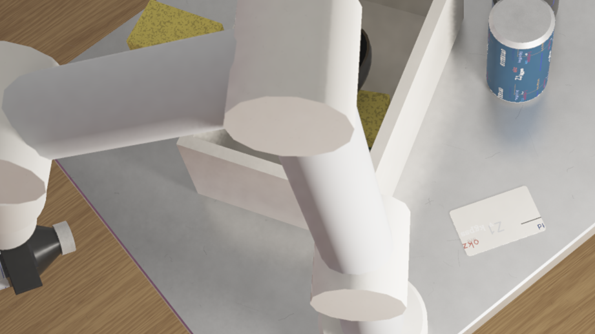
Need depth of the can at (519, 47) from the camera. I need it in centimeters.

125.4 centimetres.

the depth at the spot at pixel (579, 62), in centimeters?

137.4 centimetres.

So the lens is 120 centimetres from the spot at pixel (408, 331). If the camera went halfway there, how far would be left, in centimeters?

60 centimetres.

